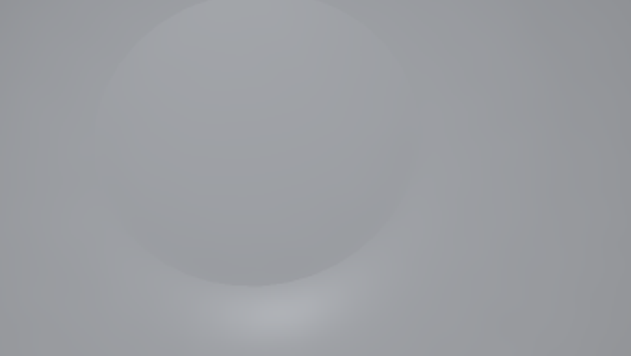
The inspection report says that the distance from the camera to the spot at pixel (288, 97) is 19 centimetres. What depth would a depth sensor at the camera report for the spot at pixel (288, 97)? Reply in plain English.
19 centimetres from the camera.
